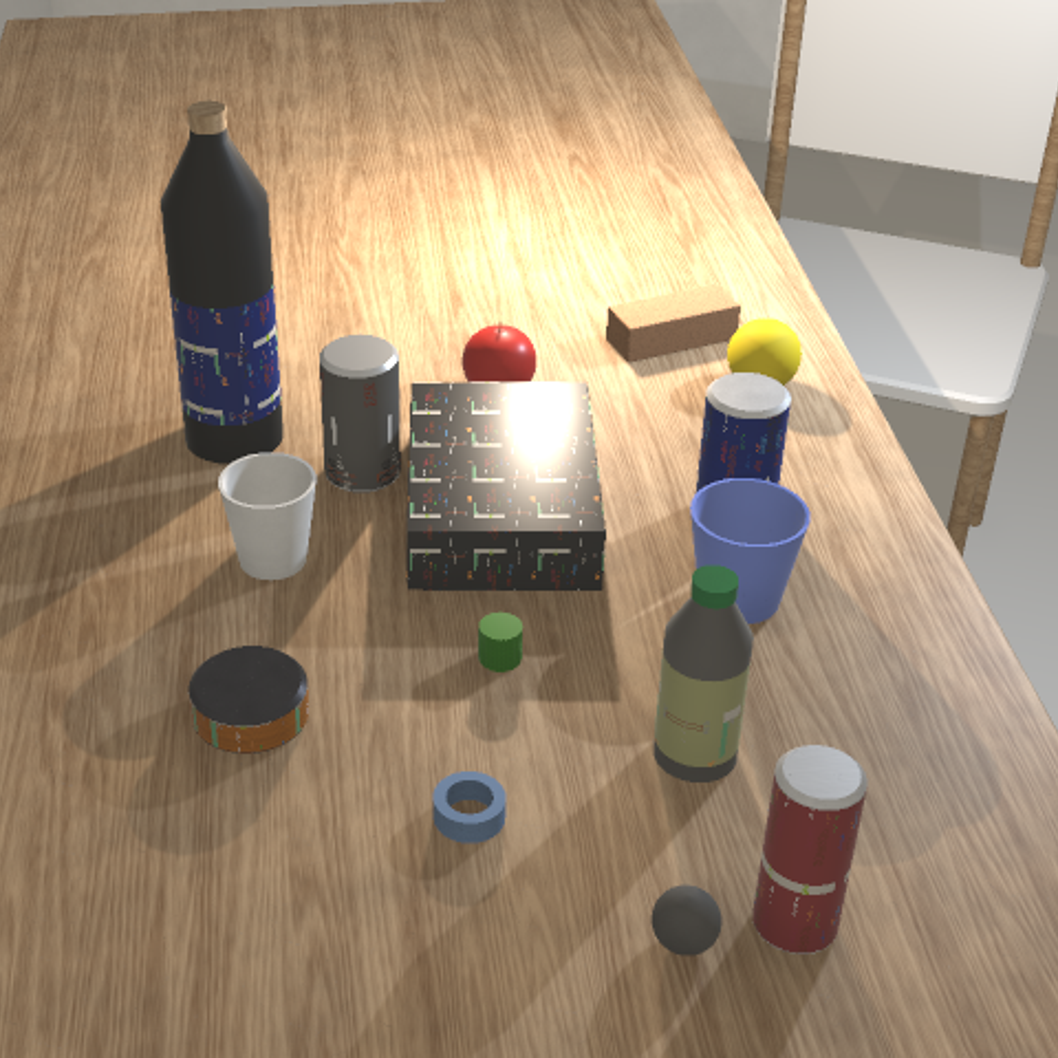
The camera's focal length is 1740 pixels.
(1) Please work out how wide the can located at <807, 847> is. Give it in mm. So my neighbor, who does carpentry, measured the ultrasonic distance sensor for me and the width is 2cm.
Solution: 52 mm
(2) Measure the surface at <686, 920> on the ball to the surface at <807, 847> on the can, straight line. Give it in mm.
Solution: 89 mm
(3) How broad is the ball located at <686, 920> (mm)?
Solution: 41 mm
